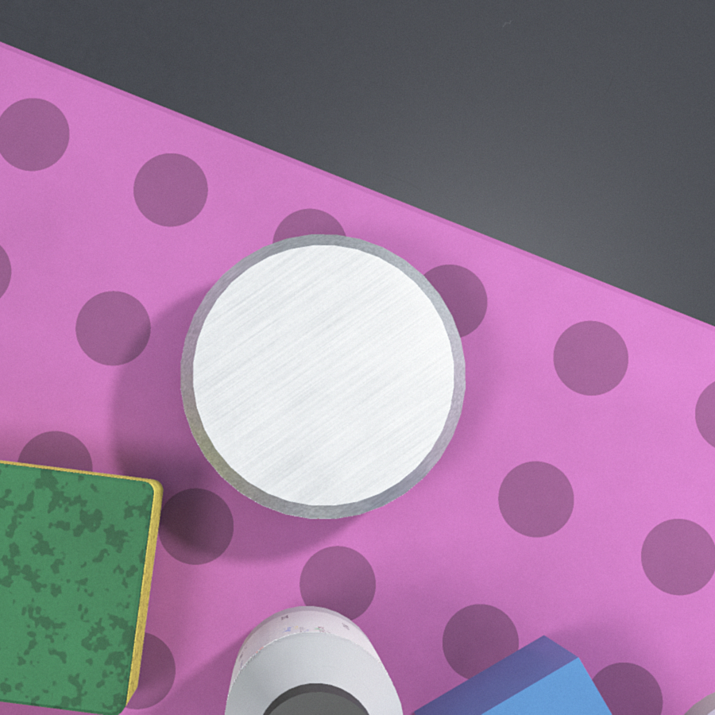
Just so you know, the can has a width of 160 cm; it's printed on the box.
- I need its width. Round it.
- It looks closer to 8 cm, so I'd double-check that 160 cm.
